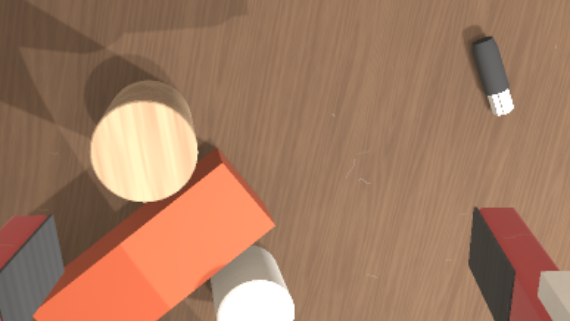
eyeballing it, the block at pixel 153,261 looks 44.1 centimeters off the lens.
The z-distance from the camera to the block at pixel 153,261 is 32.3 centimeters.
